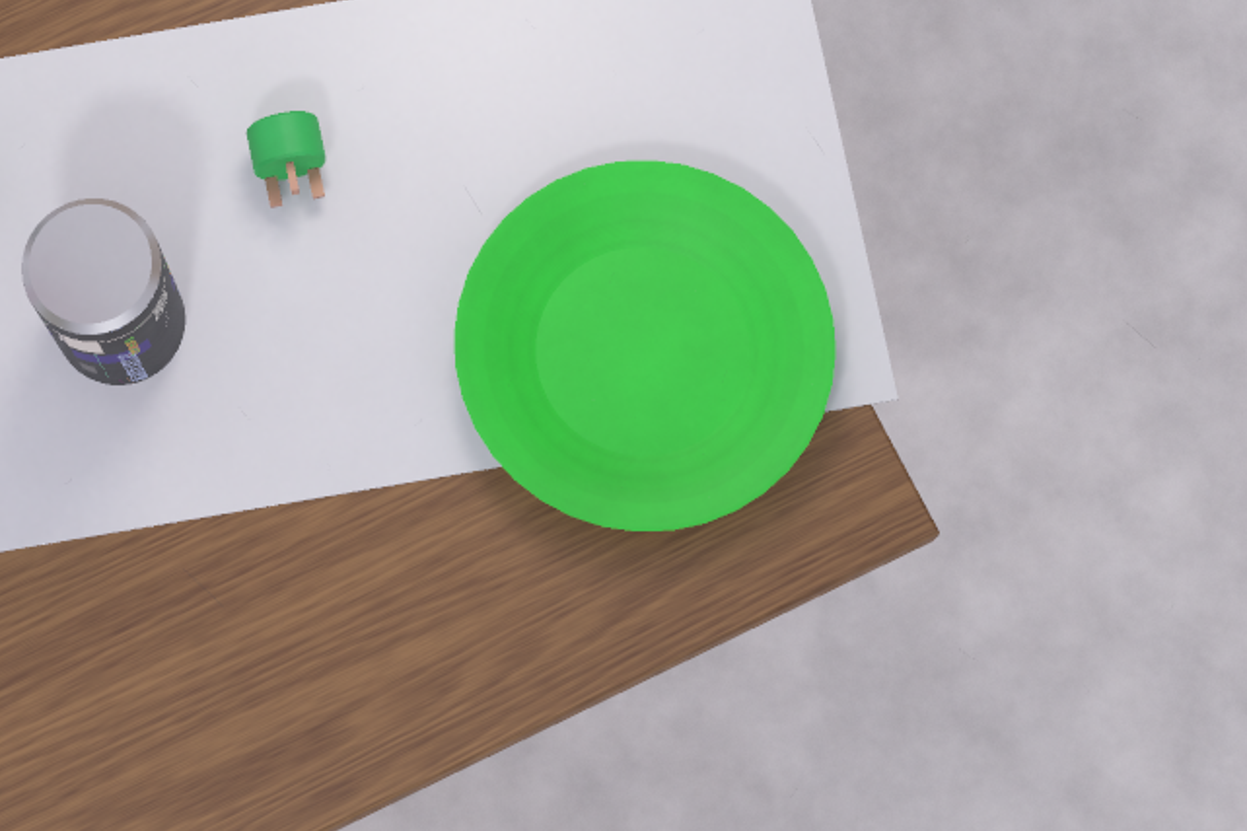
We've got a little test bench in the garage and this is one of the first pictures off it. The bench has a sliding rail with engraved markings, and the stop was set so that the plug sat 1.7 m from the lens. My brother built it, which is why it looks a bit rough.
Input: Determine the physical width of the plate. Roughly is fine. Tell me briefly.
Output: In reality, the plate is 0.2 m wide.
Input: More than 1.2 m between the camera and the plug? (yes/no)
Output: yes
